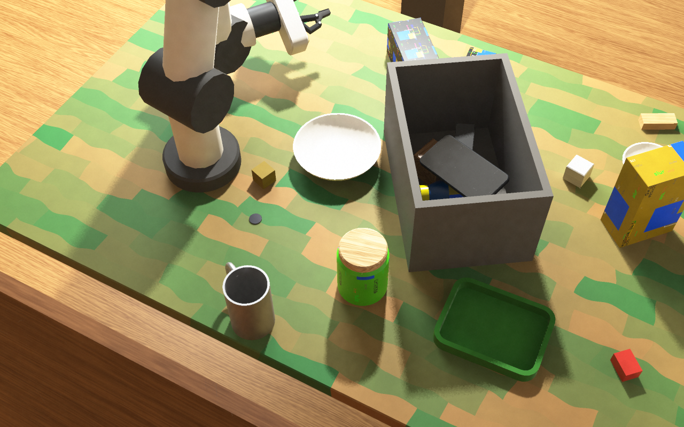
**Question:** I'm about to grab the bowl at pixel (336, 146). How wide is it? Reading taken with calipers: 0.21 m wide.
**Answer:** 0.21 m

